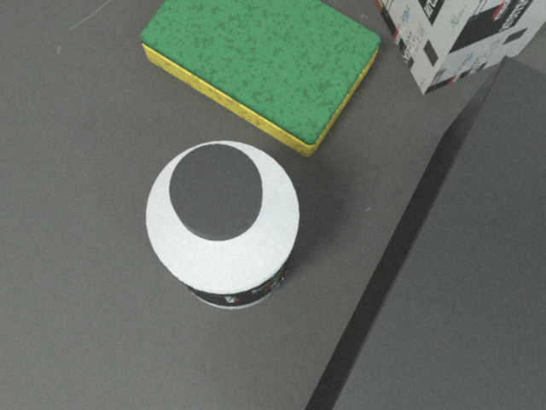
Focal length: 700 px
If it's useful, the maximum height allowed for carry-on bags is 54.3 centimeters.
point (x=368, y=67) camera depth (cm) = 36.7
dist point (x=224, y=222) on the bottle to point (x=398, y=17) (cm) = 18.6
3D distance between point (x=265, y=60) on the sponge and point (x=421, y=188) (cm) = 9.8
